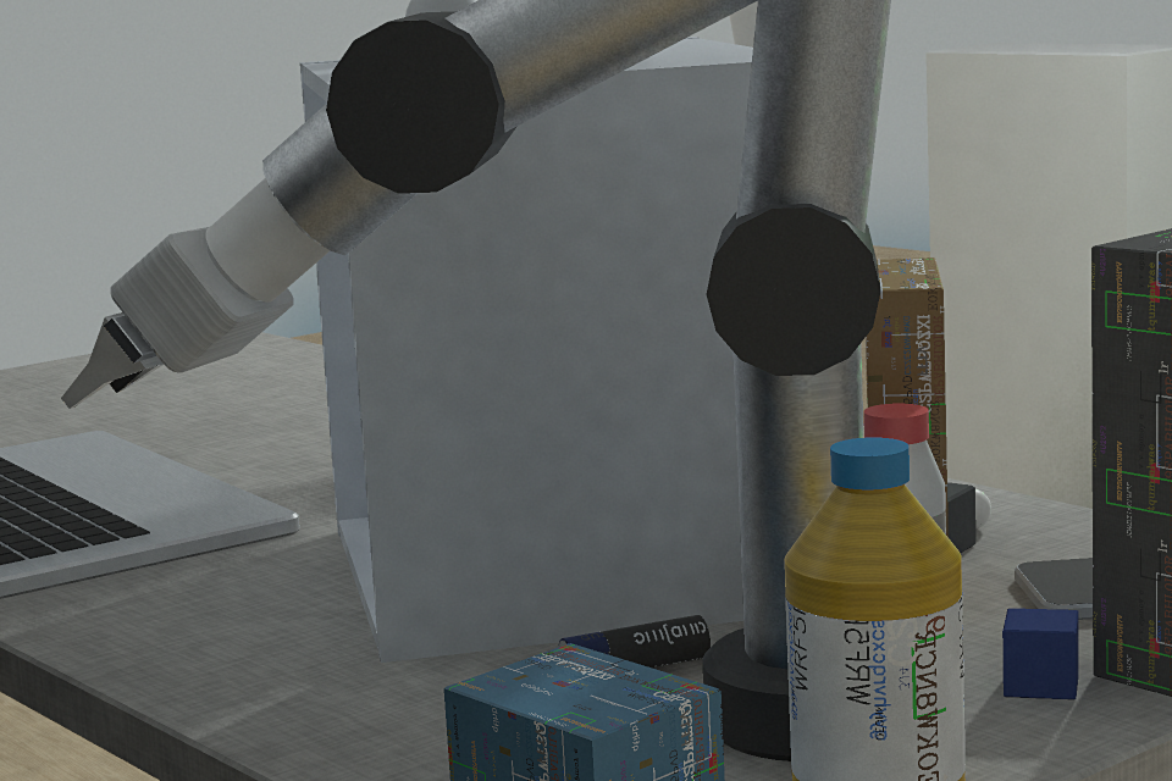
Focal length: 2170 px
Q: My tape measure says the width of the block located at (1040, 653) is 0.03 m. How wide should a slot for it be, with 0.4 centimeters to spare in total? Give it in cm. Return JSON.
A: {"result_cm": 3.4}
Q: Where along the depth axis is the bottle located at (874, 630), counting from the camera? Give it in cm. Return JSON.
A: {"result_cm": 74.5}
